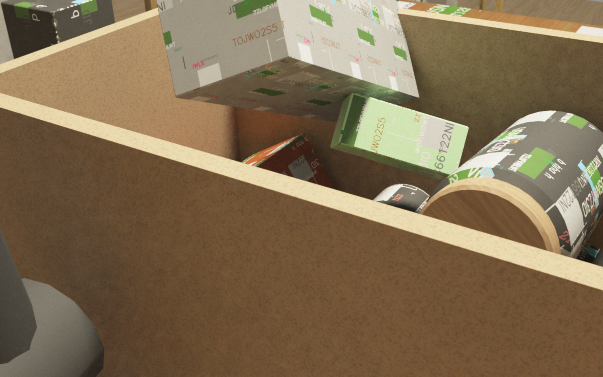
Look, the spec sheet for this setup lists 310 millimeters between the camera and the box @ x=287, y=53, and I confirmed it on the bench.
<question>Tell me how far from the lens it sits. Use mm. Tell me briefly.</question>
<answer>It's 310 millimeters away.</answer>
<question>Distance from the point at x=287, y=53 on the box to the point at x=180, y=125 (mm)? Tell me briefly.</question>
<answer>I get 250 millimeters.</answer>
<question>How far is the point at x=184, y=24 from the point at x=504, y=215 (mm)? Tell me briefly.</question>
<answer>179 millimeters</answer>
